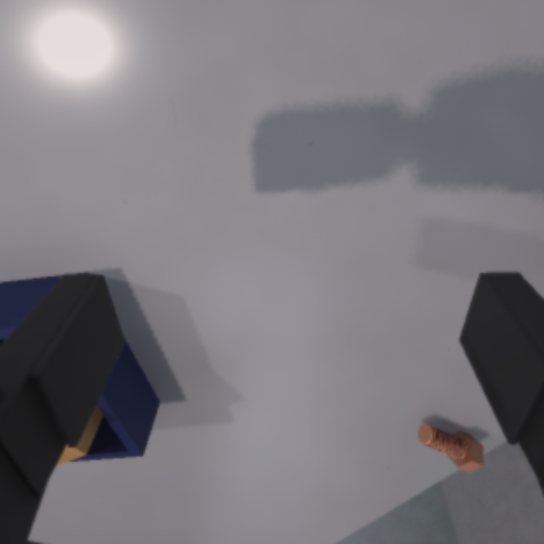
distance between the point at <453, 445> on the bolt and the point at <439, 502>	2624mm
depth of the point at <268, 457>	298mm
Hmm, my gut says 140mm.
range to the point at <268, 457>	298mm
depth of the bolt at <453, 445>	253mm
